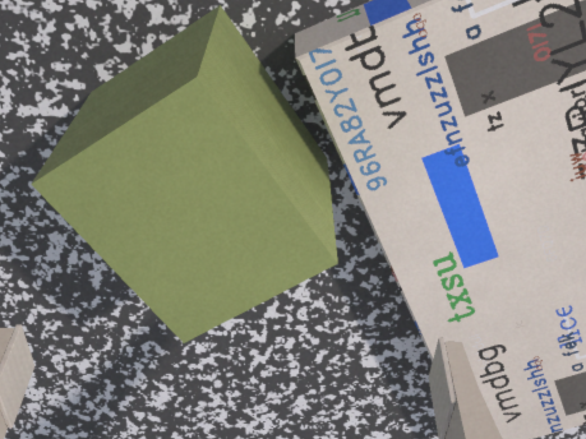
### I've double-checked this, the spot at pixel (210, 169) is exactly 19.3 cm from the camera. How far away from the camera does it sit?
That's 19.3 cm.

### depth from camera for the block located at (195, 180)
19.5 cm from the camera.

